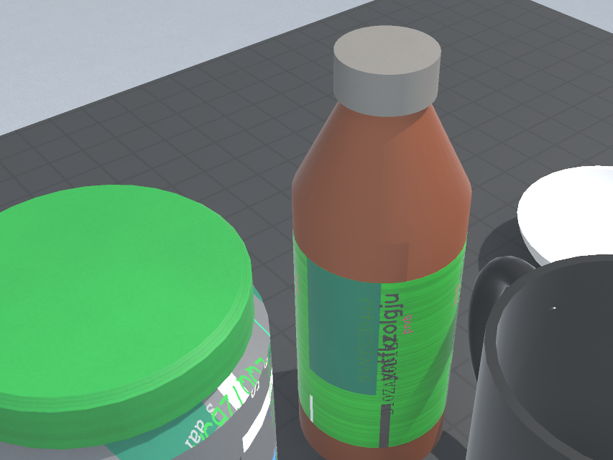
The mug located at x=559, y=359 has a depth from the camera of 28.1 centimeters.
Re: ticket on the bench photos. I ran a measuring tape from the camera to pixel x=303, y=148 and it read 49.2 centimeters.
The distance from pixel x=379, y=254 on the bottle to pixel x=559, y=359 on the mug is 7.3 centimeters.
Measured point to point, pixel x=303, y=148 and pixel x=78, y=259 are 30.3 centimeters apart.
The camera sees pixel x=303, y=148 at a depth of 49.2 centimeters.
